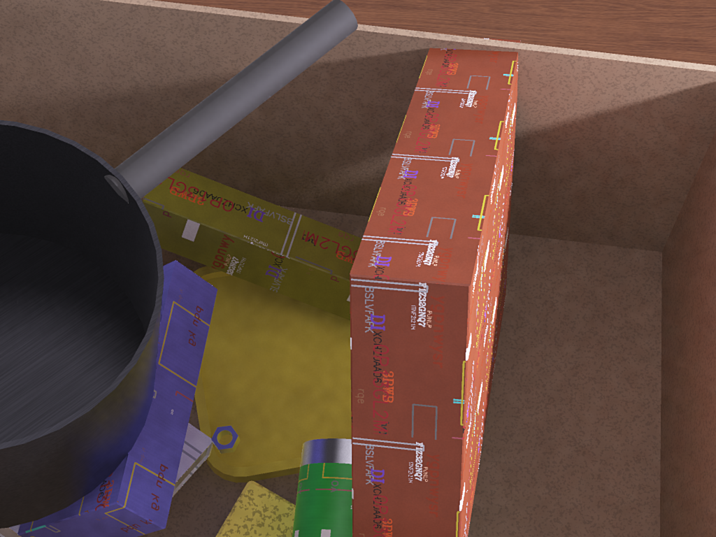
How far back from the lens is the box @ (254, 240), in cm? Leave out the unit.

95.2

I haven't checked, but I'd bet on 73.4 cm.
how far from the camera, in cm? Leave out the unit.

95.2

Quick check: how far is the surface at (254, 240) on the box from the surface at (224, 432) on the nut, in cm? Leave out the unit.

13.5

